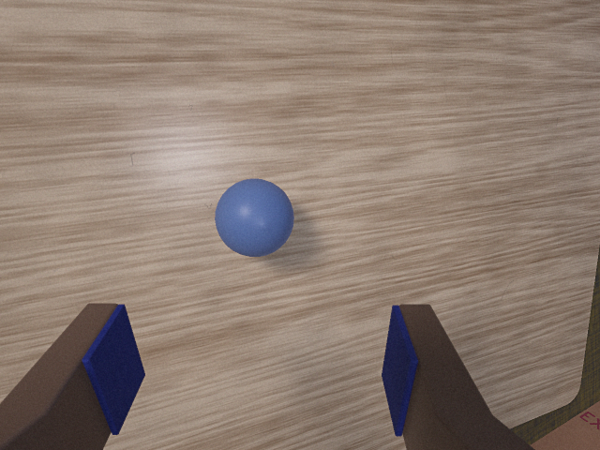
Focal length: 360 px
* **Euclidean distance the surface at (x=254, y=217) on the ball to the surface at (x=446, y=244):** 0.14 m
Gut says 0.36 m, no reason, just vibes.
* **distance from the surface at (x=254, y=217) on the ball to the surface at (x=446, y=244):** 0.14 m
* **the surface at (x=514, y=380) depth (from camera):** 0.29 m
